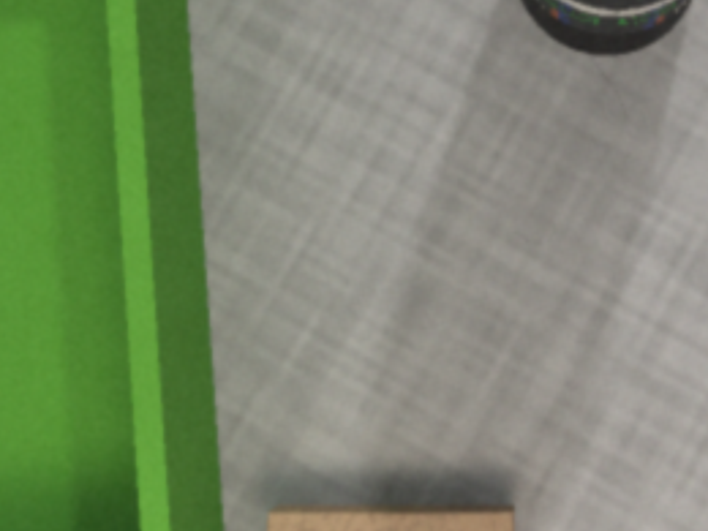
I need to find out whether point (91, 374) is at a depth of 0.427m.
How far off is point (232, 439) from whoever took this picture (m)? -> 0.537
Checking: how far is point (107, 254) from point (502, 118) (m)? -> 0.132
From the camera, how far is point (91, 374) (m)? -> 0.54
